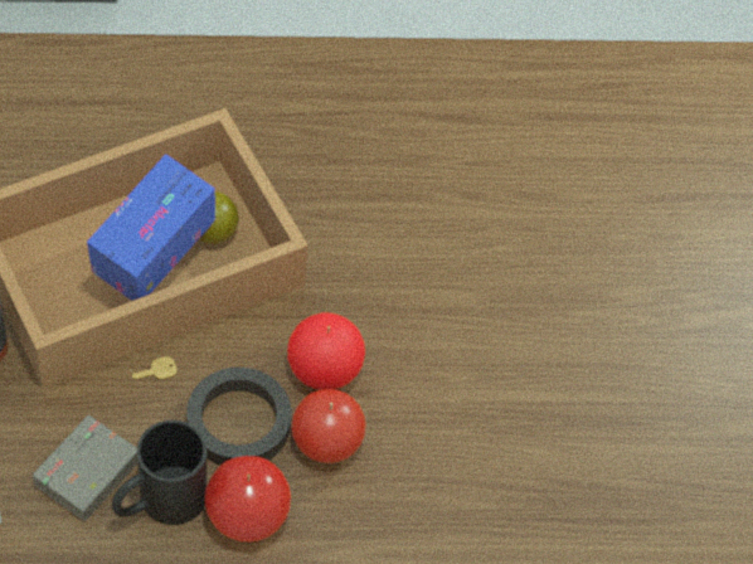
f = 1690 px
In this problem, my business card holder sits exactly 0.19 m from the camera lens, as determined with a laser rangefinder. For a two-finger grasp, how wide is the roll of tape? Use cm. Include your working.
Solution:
Distance ~ 170.1 cm
Edge pixels: (188, 420), (289, 409)
Span in the image = sqrt((289 - 188)**2 + (420 - 409)**2) = 102 px
True span = distance * span in the image / focal length = 170.1 * 102 / 1690 = 10.3 cm
